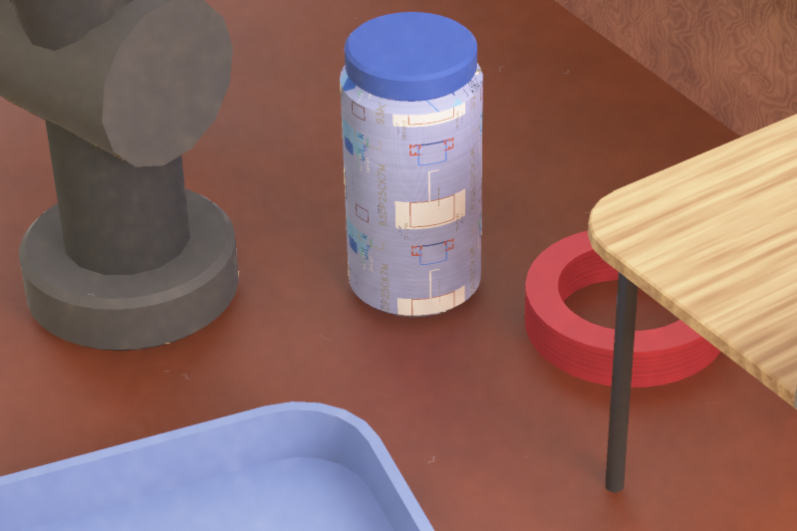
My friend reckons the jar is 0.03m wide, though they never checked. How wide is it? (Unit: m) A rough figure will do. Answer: 0.07m.
